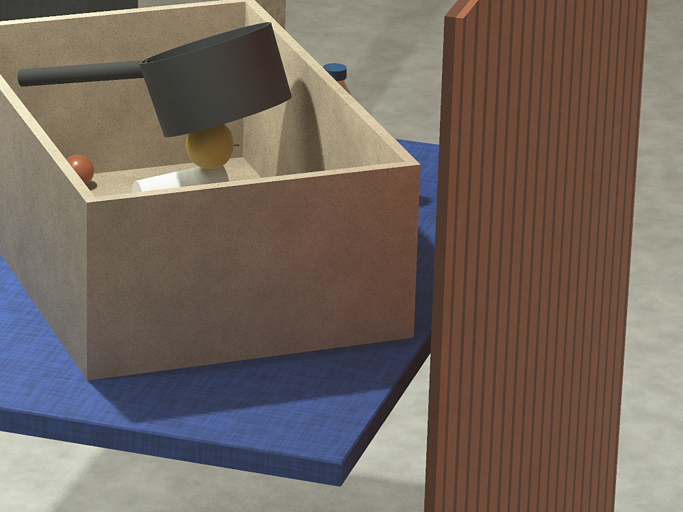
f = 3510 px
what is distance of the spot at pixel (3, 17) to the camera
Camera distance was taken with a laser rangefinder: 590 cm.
590 cm
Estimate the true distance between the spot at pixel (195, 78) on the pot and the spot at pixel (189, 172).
18 cm
